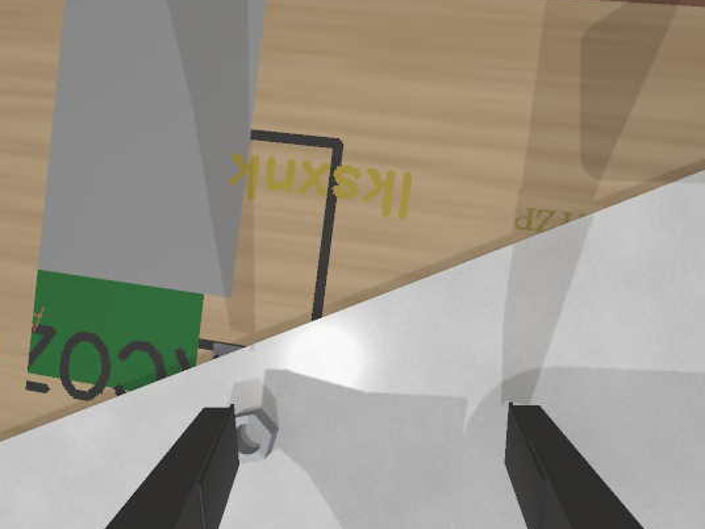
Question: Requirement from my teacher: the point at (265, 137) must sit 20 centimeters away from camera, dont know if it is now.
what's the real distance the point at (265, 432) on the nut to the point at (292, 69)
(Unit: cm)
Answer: about 10.2 centimeters

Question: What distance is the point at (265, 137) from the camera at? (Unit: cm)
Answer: about 17.7 centimeters

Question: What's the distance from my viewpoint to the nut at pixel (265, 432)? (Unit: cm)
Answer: about 16.8 centimeters

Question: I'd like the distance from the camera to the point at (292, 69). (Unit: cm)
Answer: about 17.5 centimeters

